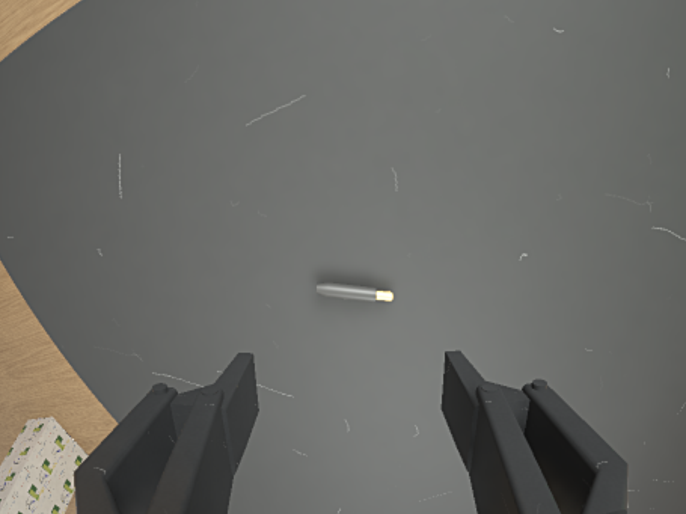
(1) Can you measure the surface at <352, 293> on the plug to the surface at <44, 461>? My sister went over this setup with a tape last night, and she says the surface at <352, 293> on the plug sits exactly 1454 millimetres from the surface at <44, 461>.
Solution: The stated value is 1454 millimetres.
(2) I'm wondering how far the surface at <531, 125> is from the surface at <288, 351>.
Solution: It comes to 190 millimetres.
